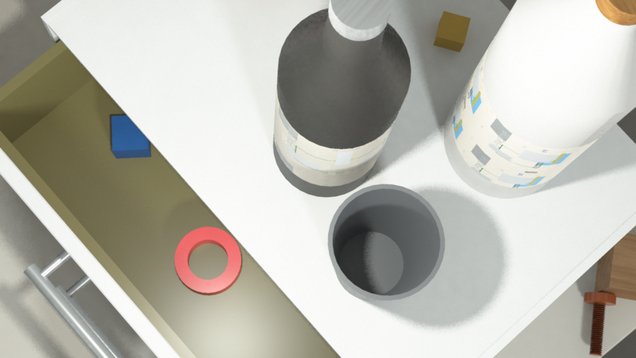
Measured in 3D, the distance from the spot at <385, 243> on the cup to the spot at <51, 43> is 18 inches.
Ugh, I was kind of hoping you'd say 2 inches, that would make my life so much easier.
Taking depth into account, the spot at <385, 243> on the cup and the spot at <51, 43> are 18 inches apart.
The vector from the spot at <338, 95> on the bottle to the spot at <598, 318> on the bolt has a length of 21 inches.
